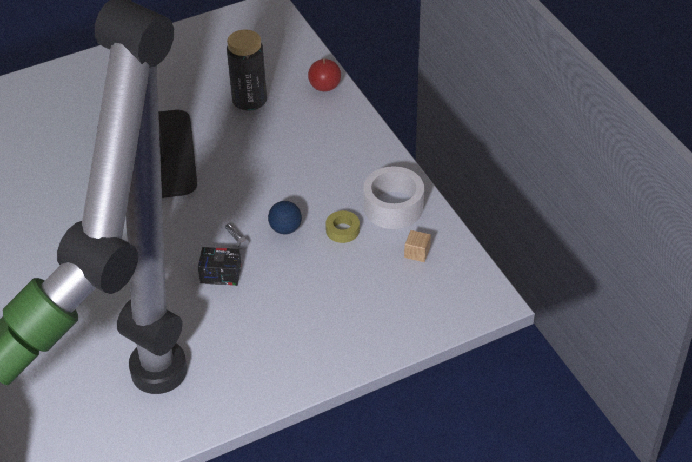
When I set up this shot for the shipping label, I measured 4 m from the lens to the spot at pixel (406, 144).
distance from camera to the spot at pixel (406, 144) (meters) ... 4
